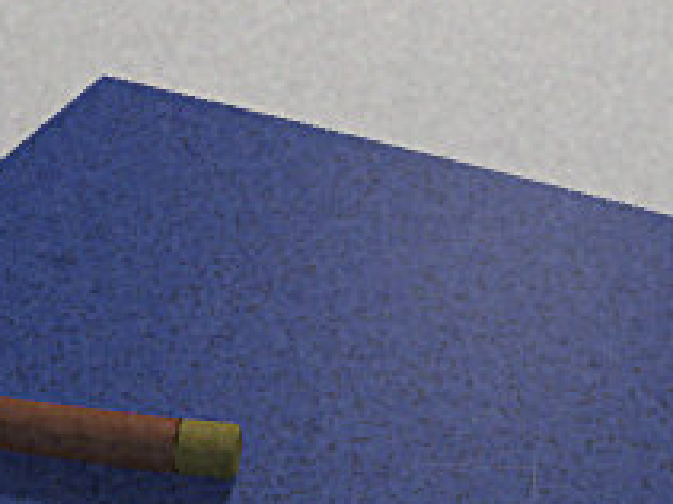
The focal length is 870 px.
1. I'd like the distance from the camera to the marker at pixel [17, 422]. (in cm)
18.4 centimeters
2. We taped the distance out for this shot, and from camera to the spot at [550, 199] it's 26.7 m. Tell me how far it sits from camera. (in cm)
About 26.7 centimeters, going by the photo. Is 26.7 m a typo?
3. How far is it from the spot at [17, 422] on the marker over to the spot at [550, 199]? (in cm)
16.9 centimeters
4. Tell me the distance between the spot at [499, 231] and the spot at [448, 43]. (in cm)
11.8 centimeters
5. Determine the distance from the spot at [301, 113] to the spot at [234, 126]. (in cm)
2.5 centimeters
